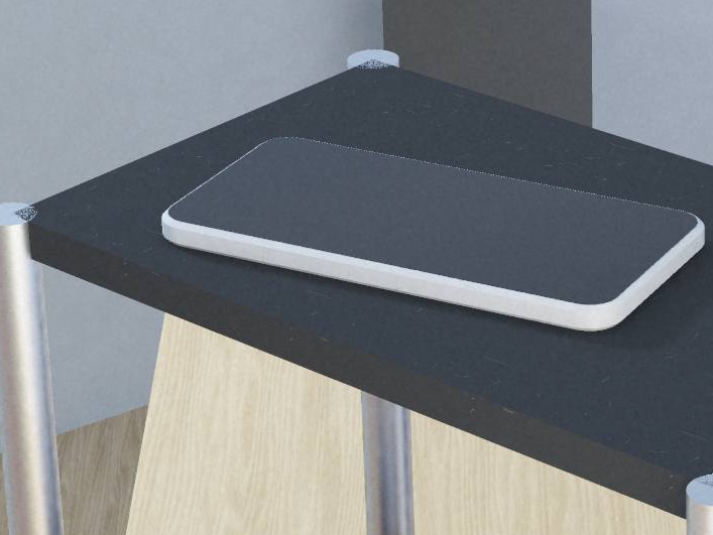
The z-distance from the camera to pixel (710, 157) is 428.7 centimeters.
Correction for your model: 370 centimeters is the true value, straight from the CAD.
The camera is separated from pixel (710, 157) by 370 centimeters.
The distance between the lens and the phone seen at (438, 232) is 88.1 centimeters.
